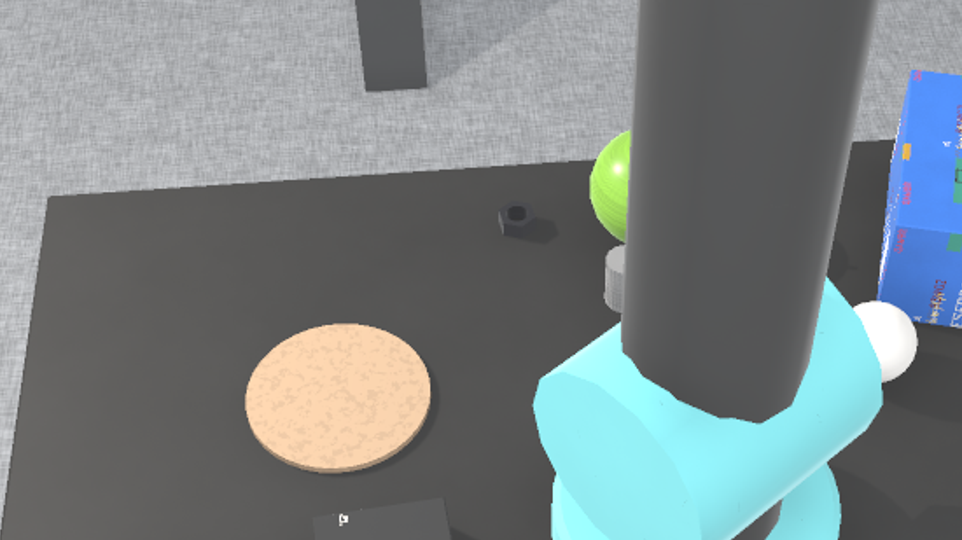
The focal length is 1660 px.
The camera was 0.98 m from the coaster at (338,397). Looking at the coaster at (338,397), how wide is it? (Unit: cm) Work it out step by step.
Distance from the camera ≈ 98.0 cm (your figure)
Opposite edges: (246, 409), (428, 387)
Span in pixels = √((428 - 246)² + (409 - 387)²) = 183 px
Real span = distance from the camera · span in pixels / focal length = 98.0 · 183 / 1660 = 10.8 cm
